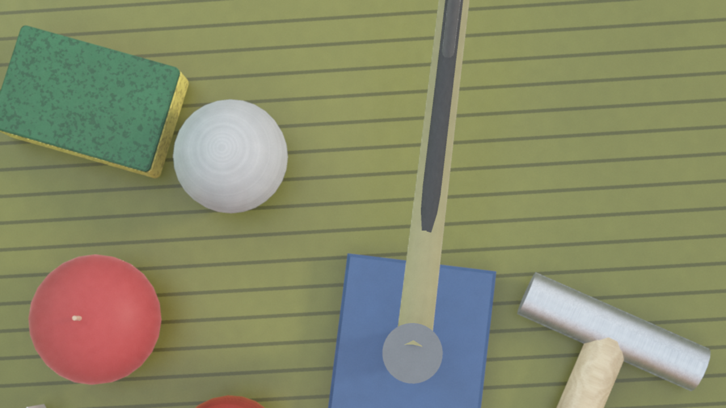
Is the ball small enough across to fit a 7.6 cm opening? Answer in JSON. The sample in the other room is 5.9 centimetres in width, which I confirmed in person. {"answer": true}
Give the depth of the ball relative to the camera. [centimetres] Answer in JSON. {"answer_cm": 67.9}
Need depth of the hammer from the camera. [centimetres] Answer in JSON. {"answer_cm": 70}
